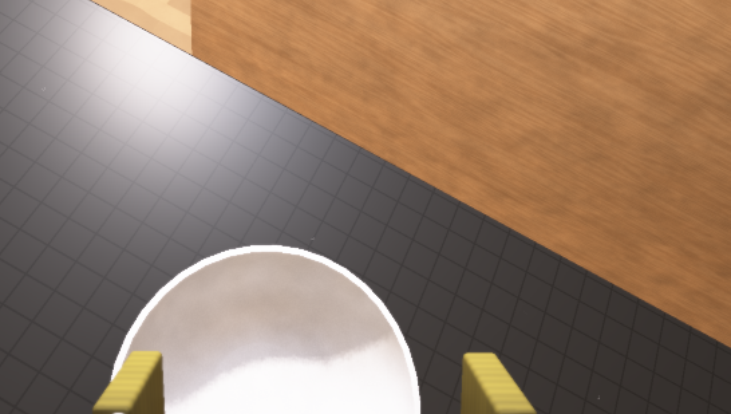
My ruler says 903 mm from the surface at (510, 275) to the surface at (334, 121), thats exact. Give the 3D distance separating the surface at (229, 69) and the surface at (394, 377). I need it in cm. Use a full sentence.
Going straight from the surface at (229, 69) to the surface at (394, 377) covers 109.3 cm.
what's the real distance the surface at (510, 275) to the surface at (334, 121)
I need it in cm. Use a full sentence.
Measured point to point, the surface at (510, 275) and the surface at (334, 121) are 90.3 cm apart.
